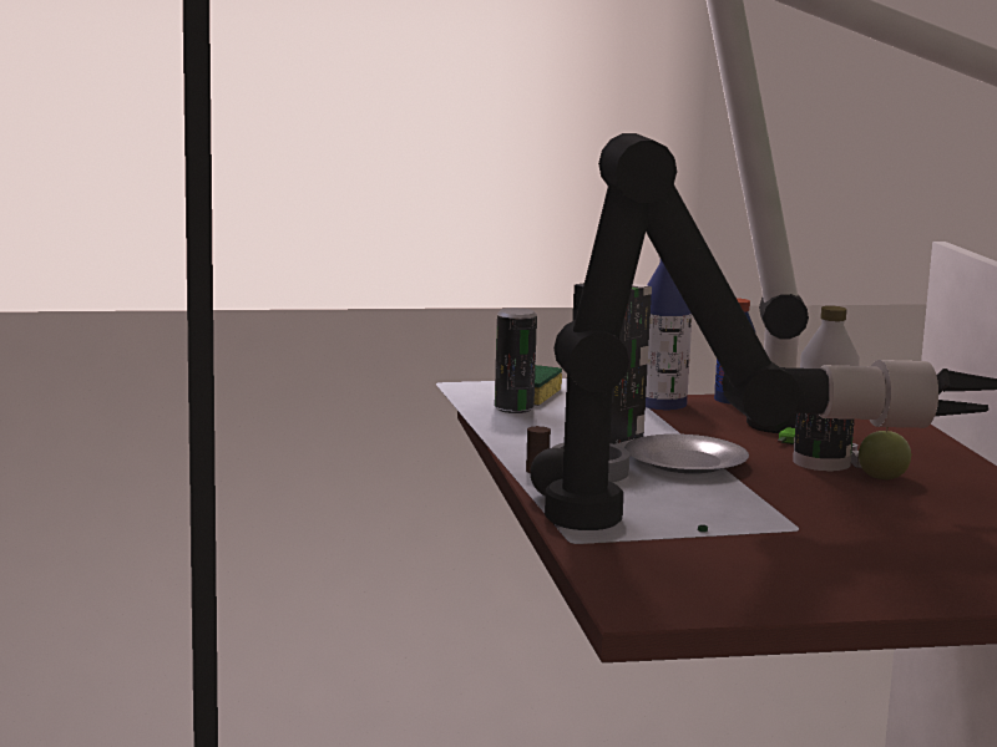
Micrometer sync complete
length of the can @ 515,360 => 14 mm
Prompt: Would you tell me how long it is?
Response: Roughly 14 cm. The 14 mm figure must have the wrong number or unit.

